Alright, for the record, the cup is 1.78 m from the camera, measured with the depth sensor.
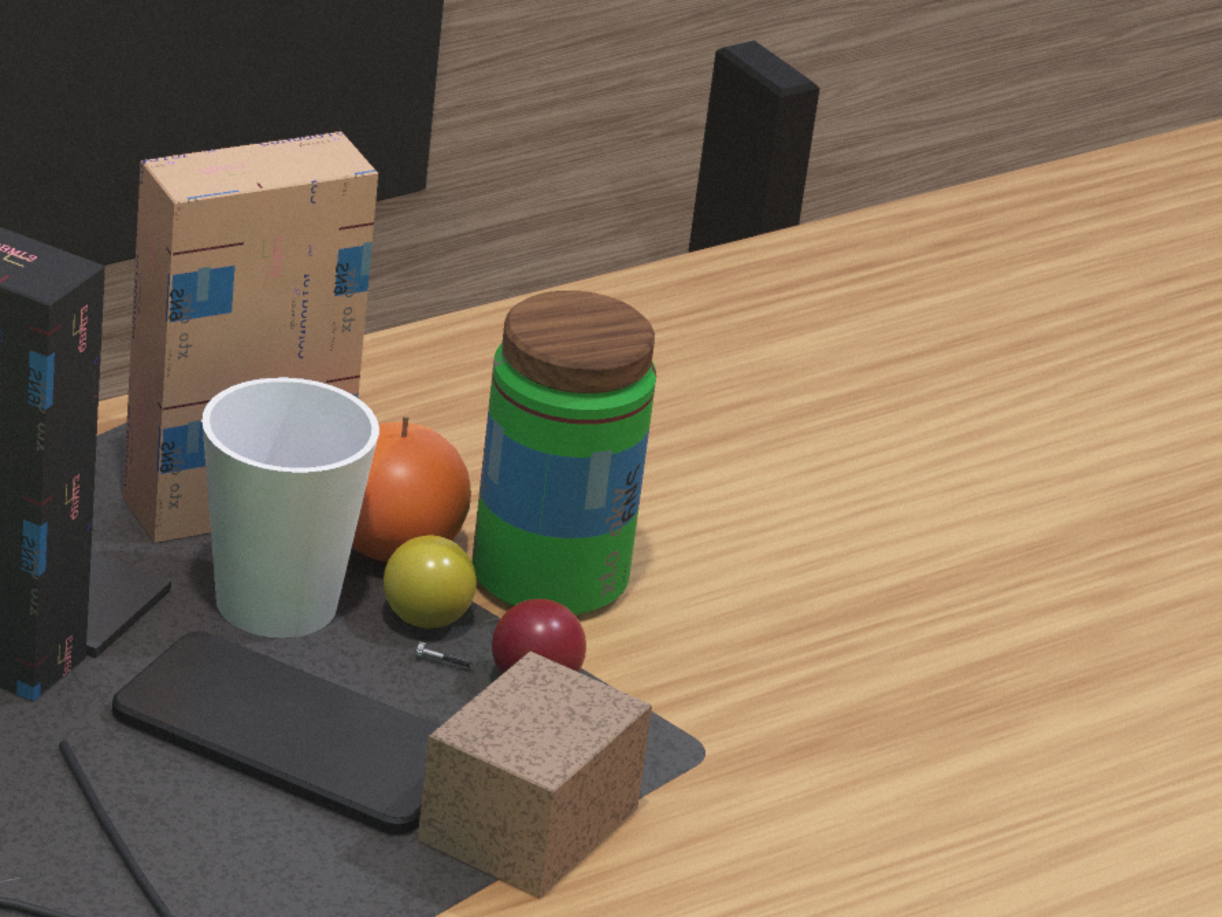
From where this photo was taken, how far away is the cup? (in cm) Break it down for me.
Distance = 178.0 cm (your figure)
There's nothing to calculate: the depth is 178.0 cm.
